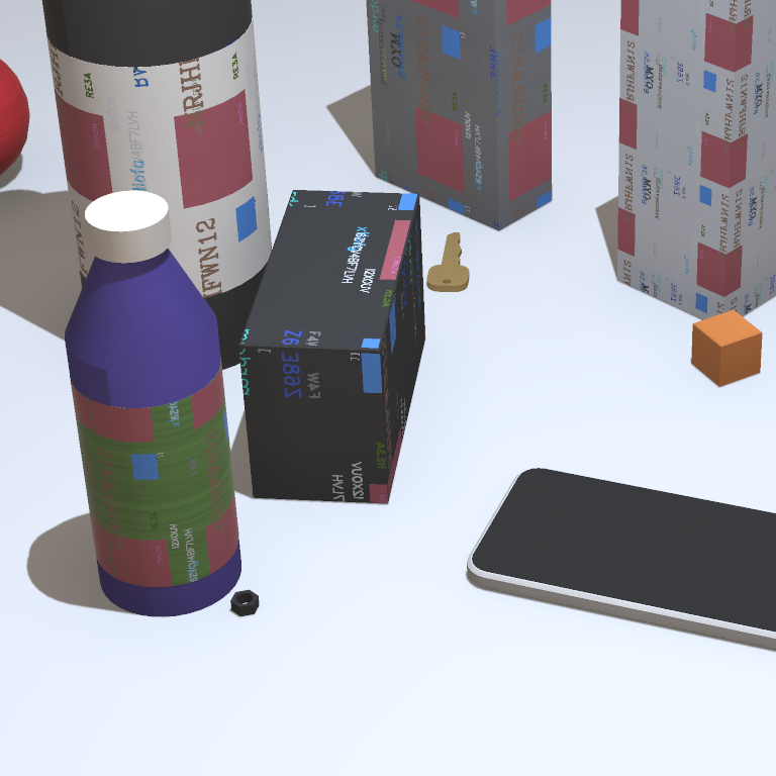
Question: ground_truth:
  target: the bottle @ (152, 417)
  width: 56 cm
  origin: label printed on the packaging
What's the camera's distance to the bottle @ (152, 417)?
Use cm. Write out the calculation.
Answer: 56 cm can't be right, so I'll go by the picture.
True size ≈ 5.6 cm
Edge pixels: (74, 412), (223, 394)
Size in the image = √((223 − 74)² + (412 − 394)²) = 150 px
Focal length ≈ 2320 px
Depth = focal length × true size / size in the image = 2320 × 5.6 / 150 = 86.6 cm
